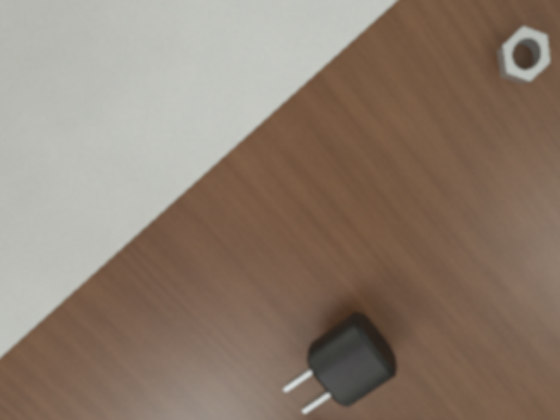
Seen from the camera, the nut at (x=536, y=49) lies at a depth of 16 centimeters.
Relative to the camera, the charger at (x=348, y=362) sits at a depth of 16.3 centimeters.
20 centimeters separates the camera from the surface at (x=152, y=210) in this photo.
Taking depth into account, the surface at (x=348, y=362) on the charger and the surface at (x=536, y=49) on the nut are 13.6 centimeters apart.
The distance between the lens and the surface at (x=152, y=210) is 20 centimeters.
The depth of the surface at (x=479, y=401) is 17.7 centimeters.
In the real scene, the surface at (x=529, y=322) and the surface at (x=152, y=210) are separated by 16.6 centimeters, point to point.
